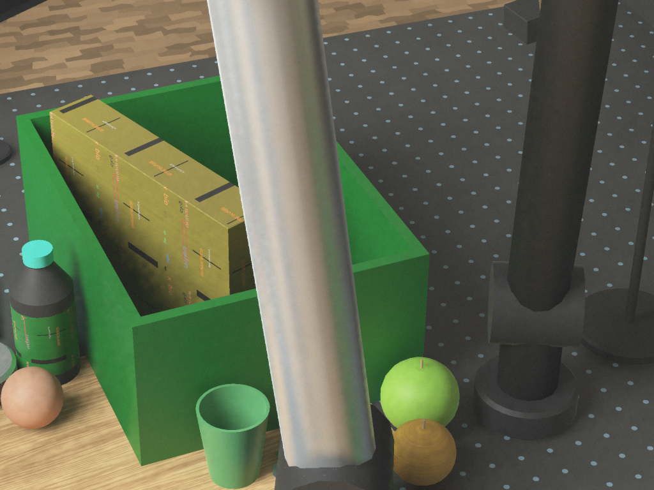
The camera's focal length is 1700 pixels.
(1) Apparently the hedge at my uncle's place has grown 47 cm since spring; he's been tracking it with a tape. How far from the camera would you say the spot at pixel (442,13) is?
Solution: I'd estimate 414 cm.
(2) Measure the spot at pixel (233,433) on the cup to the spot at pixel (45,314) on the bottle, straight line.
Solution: I get 25 cm.
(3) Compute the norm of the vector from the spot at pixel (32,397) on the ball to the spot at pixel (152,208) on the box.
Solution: Straight line: 23 cm.
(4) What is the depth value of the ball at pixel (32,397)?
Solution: About 164 cm from the camera.
